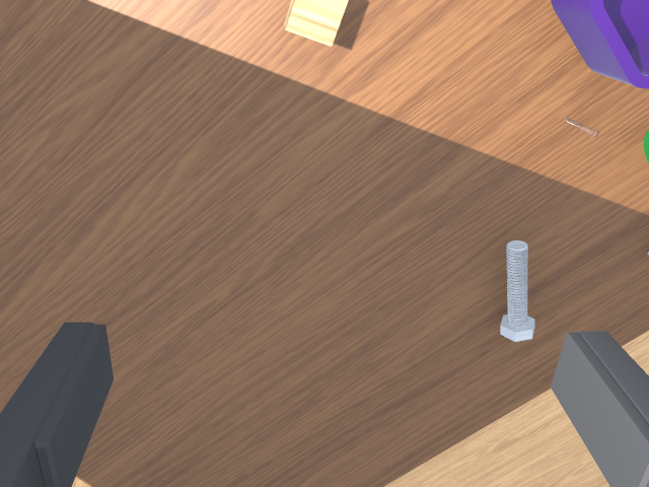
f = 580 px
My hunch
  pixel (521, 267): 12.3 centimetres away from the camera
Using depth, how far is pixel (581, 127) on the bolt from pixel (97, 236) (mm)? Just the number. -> 369
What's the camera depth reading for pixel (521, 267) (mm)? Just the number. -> 461
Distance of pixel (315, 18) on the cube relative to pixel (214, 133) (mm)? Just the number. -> 109
